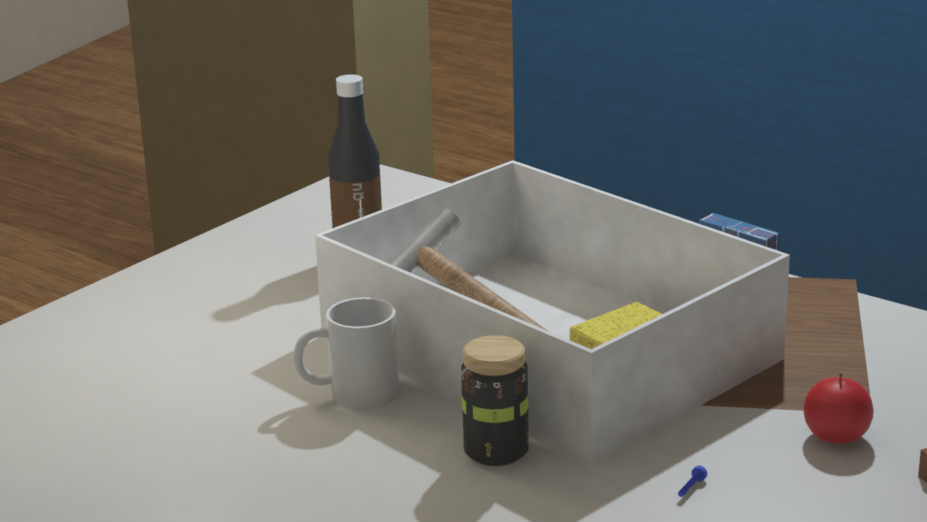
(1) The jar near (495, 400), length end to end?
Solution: About 0.12 metres.
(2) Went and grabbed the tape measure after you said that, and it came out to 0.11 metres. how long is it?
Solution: 0.11 metres.
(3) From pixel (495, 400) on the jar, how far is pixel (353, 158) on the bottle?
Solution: About 0.43 metres.
